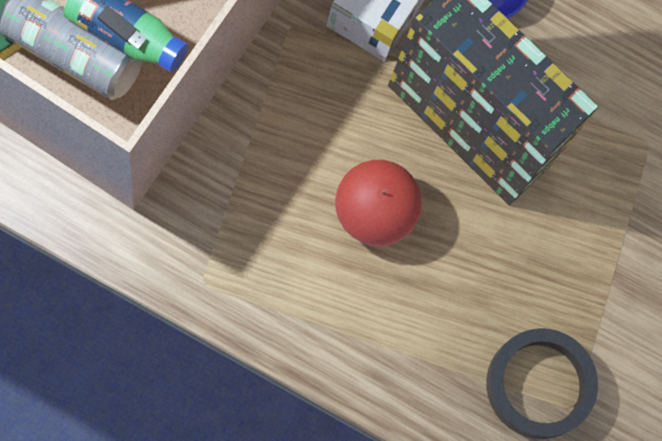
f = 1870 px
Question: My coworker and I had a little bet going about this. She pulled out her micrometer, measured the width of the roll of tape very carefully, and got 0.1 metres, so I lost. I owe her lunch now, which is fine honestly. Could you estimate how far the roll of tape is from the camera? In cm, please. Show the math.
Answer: True size ~ 10.0 cm (your figure)
Opposite edges: (492, 408), (591, 358)
Size in pixels = sqrt((591 - 492)**2 + (408 - 358)**2) = 111 px
Distance from the camera = focal length * true size / size in pixels = 1870 * 10.0 / 111 = 168.5 cm
